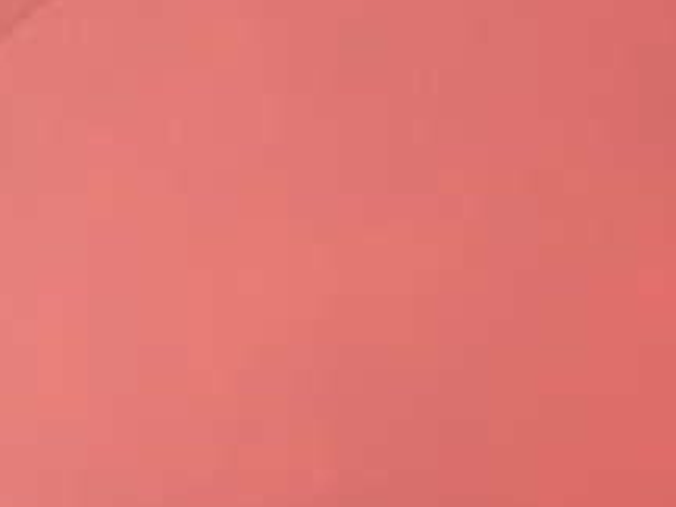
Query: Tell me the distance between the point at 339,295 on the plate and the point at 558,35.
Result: 1.4 in
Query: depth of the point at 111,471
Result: 4.2 in
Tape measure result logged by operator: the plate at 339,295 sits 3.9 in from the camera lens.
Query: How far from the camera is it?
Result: 3.9 in
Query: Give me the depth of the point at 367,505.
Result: 4.2 in
